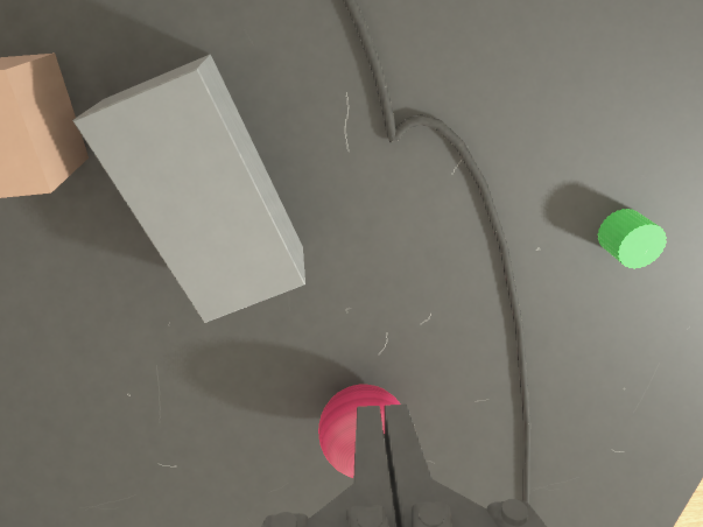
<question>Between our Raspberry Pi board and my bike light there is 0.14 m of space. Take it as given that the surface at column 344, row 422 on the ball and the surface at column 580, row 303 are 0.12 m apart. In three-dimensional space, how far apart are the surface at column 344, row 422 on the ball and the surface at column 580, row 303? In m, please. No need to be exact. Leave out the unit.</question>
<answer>0.12</answer>
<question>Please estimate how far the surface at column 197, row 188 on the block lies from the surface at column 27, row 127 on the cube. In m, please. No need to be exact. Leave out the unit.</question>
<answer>0.05</answer>
